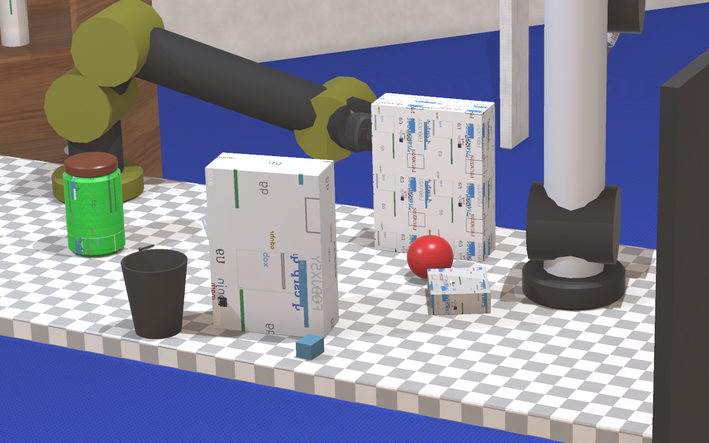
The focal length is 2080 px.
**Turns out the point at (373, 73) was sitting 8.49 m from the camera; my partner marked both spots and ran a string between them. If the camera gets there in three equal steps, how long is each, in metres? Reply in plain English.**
Going by the figure you gave, it's 2.83 m.

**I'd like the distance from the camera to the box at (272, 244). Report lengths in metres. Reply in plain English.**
The camera sees the box at (272, 244) at a depth of 3.43 m.

